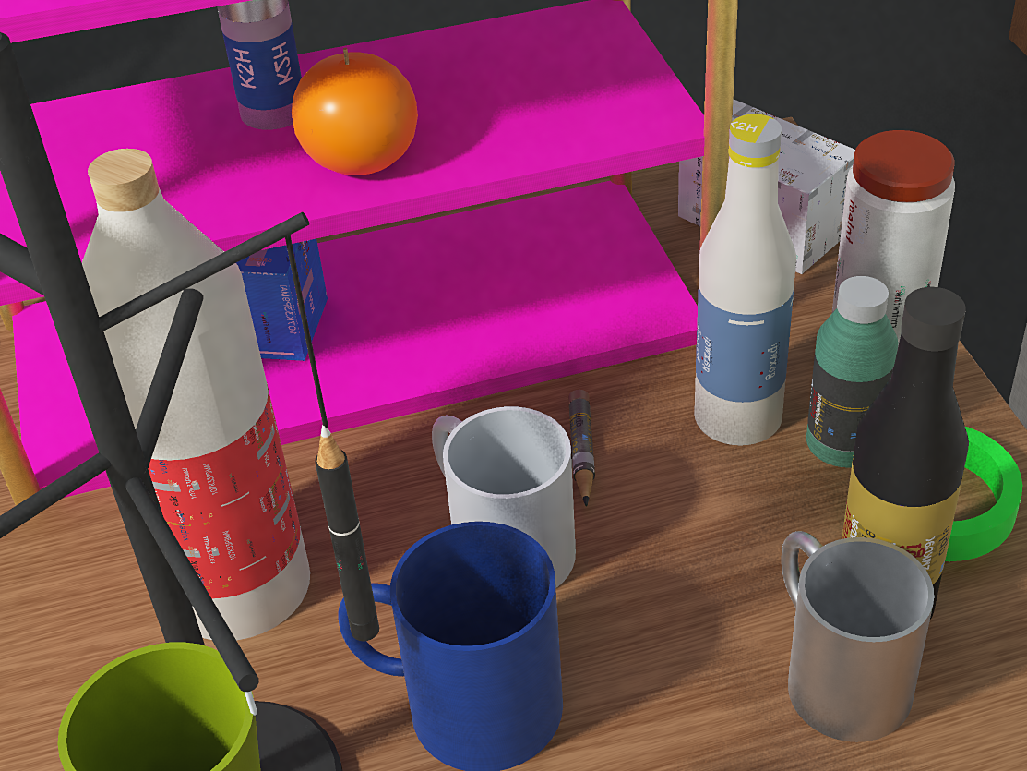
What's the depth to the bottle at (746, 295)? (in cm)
91.8 cm

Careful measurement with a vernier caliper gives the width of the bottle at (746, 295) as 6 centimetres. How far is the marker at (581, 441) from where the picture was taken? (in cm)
102 cm

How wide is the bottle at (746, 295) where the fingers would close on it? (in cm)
6 cm

